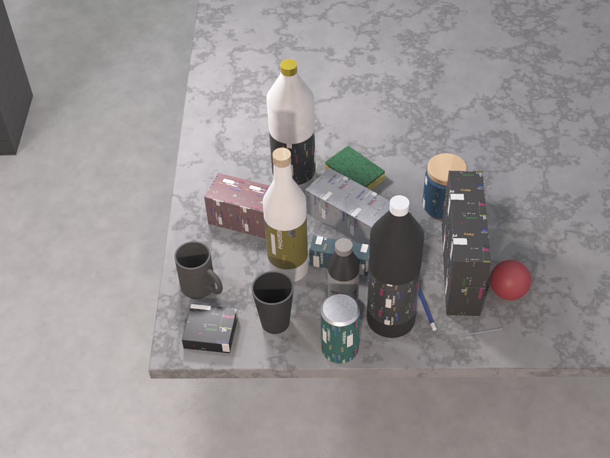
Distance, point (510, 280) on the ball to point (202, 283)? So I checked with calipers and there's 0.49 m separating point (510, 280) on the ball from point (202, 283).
Going straight from point (510, 280) on the ball to point (202, 283) covers 0.49 m.
